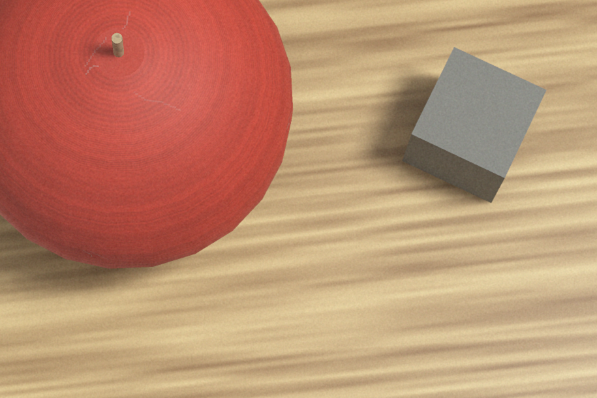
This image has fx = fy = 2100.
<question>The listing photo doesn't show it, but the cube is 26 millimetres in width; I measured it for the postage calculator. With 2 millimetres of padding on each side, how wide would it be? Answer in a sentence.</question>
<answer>That would be 30 millimetres.</answer>
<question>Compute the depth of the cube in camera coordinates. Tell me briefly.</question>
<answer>540 millimetres.</answer>
